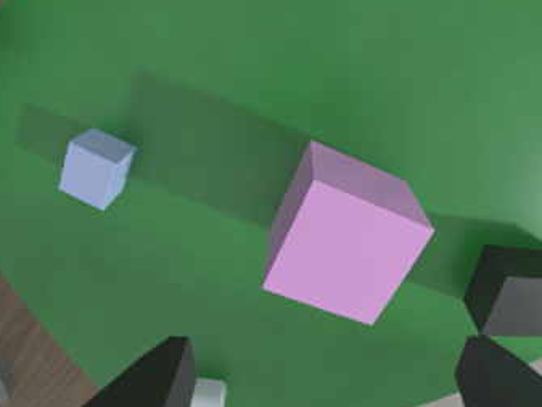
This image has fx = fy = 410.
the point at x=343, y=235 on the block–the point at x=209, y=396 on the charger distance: 17.9 cm
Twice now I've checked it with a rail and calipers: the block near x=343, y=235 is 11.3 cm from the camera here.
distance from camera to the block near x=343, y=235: 11.3 cm
